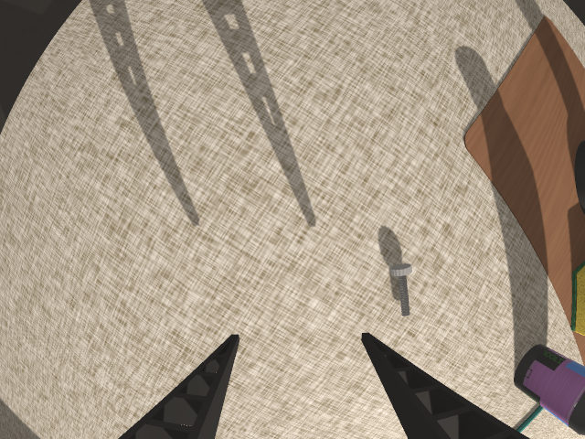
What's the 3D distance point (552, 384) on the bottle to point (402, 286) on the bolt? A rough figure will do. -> The Euclidean distance from point (552, 384) on the bottle to point (402, 286) on the bolt measures 18 cm.
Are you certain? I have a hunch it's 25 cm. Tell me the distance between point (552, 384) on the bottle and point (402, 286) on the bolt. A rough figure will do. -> A string stretched from point (552, 384) on the bottle to point (402, 286) on the bolt would measure 18 cm.
